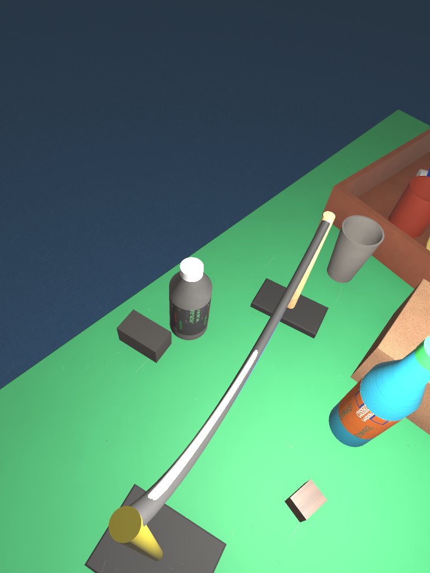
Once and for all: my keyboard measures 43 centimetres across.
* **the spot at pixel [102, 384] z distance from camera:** 56 centimetres.
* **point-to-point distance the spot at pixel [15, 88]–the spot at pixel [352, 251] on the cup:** 207 centimetres.
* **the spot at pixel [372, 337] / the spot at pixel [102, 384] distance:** 42 centimetres.
